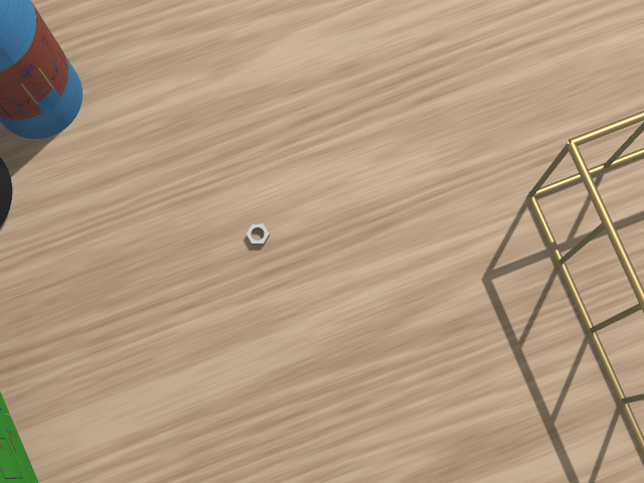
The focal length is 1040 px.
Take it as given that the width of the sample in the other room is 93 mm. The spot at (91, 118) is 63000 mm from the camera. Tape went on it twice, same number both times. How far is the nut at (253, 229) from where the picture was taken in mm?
670 mm

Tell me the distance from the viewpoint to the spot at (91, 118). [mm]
Roughly 691 mm. The 63000 mm figure must have the wrong number or unit.

